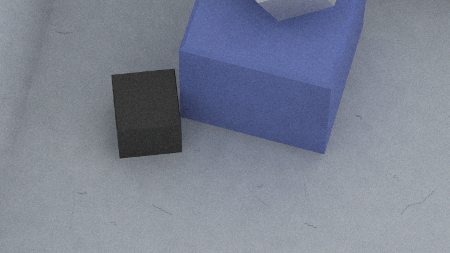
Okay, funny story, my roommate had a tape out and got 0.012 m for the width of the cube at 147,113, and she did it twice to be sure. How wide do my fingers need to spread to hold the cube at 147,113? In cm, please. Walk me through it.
Real span ≈ 1.2 cm, as given
So the width is 1.2 cm.
